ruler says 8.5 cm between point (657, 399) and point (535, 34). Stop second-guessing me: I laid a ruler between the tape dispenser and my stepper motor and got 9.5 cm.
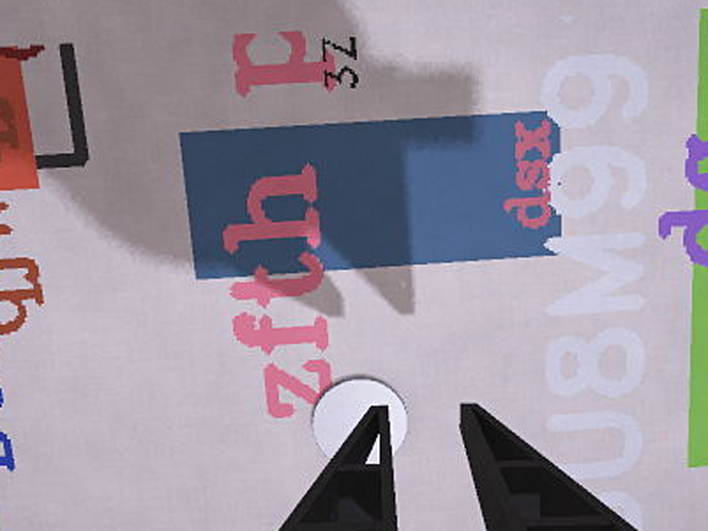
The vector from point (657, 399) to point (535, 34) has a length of 8.5 cm.
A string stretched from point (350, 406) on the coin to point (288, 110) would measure 6.4 cm.
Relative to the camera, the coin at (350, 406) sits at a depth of 14.4 cm.
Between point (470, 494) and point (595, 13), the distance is 10.8 cm.
